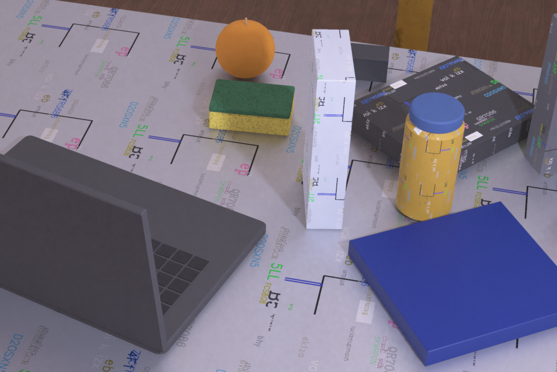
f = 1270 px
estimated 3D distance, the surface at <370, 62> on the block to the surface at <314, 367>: 490 mm
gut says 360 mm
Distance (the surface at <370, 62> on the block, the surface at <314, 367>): 490 mm
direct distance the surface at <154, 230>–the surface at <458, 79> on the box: 442 mm
